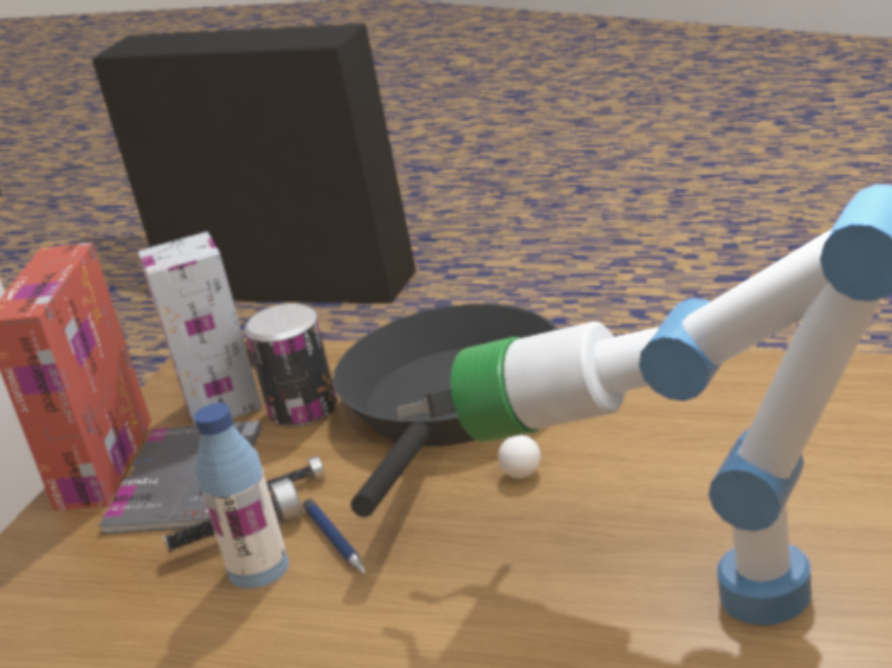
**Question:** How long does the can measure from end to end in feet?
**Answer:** about 0.4 feet

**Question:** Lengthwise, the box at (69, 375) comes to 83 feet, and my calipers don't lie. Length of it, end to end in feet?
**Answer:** About 0.8 feet, going by the photo. Is 83 feet a typo?

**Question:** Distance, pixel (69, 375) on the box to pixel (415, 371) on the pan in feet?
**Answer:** about 1.2 feet

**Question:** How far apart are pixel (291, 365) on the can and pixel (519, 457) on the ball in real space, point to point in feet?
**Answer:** about 0.9 feet

